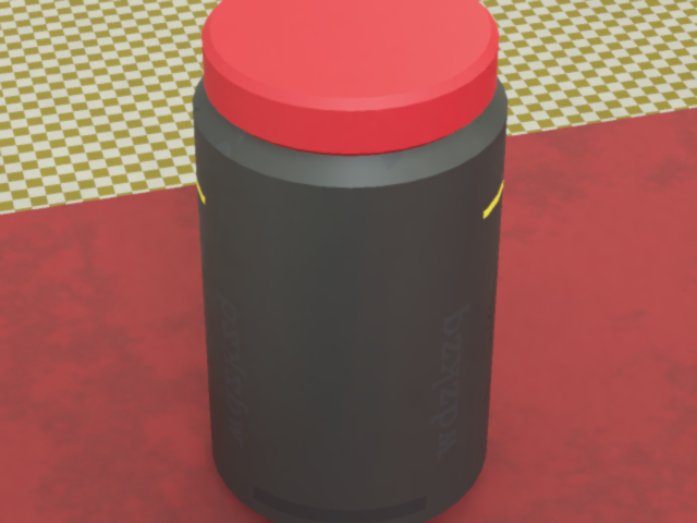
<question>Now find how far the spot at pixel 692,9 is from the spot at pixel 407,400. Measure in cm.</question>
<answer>220 centimetres</answer>
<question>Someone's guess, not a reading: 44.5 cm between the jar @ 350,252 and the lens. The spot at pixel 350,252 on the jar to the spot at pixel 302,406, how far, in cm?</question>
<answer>4.9 centimetres</answer>
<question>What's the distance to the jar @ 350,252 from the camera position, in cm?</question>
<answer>41.1 centimetres</answer>
